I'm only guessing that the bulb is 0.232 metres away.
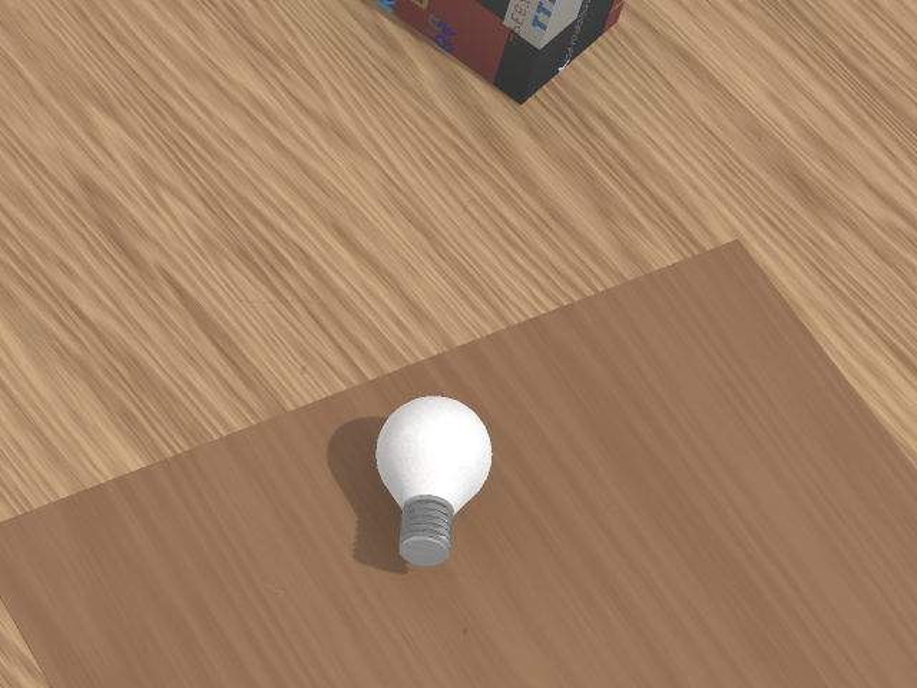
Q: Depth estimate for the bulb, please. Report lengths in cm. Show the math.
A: Physical size ≈ 2.8 cm
Edge pixels: (376, 453), (468, 499)
Size in pixels = √((468 − 376)² + (499 − 453)²) = 103 px
Focal length ≈ 2630 px
Depth = focal length × physical size ÷ size in pixels = 2630 × 2.8 ÷ 103 = 71.5 cm
